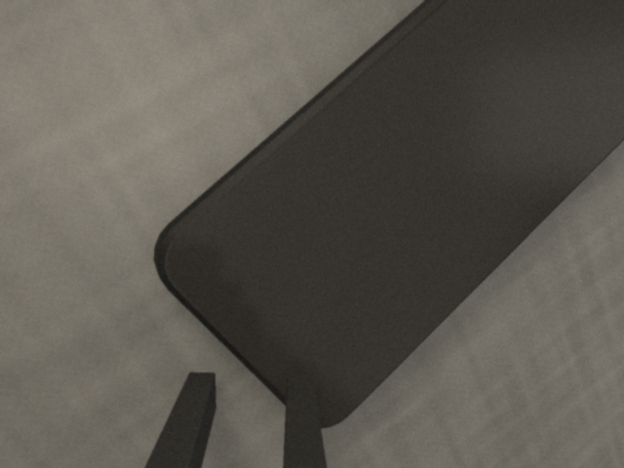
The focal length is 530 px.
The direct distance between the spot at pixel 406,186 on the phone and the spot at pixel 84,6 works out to 79 millimetres.
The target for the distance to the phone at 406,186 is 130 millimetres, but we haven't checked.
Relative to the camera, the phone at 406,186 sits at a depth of 128 millimetres.
